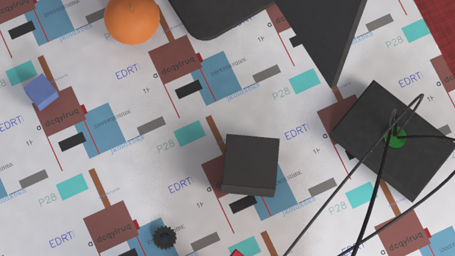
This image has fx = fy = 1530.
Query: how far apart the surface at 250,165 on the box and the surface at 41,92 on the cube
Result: 0.27m
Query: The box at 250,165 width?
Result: 0.06m
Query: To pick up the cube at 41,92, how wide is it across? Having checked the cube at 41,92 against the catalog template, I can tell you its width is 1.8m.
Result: It looks closer to 0.03m, so I'd double-check that 1.8m.
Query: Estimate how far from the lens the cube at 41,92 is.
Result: 1.83m
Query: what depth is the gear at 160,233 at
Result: 1.8m
